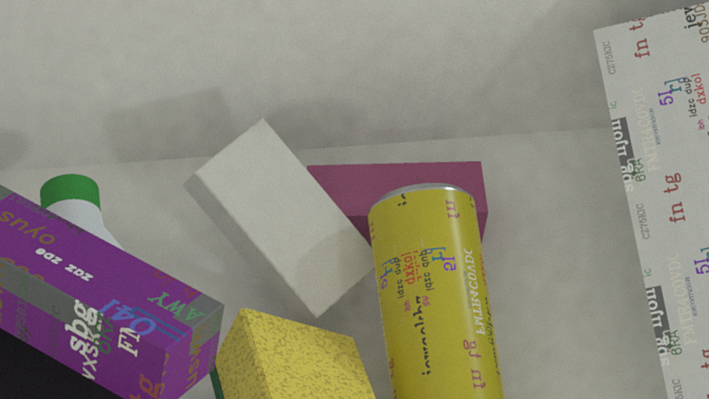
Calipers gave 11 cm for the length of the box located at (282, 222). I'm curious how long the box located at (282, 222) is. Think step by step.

Real size: about 11.0 cm (given)
So the length is 11.0 cm.
